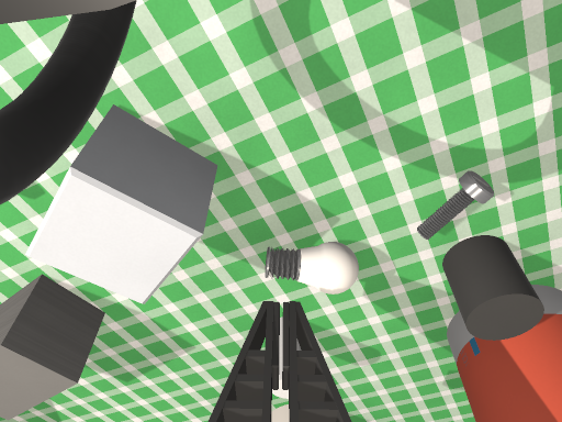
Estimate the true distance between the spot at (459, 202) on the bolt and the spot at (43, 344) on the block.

15.9 cm

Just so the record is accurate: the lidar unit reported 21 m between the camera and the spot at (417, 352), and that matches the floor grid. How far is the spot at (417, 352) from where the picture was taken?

Roughly 21.1 cm. The 21 m figure must have the wrong number or unit.

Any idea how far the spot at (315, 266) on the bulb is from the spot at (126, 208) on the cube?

7 cm

